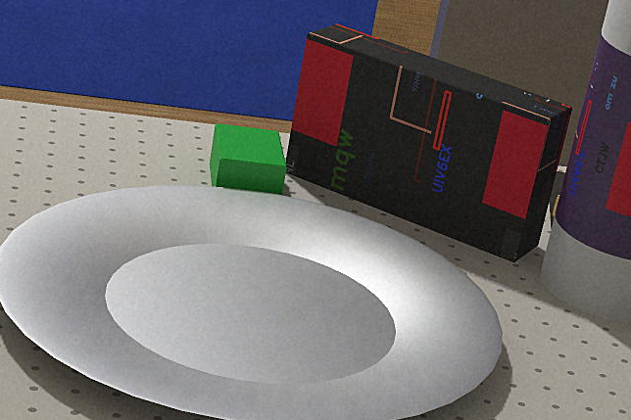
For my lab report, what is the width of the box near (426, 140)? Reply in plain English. 10.2 centimeters
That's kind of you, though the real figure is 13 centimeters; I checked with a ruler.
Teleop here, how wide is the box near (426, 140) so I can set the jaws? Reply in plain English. It's 13 centimeters, as stated.
